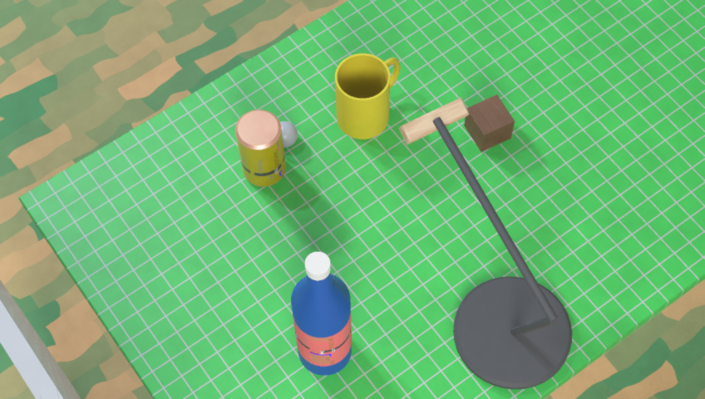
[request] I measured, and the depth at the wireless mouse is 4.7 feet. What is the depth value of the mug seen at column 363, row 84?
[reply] 6.1 feet
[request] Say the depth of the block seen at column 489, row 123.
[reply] 5.9 feet
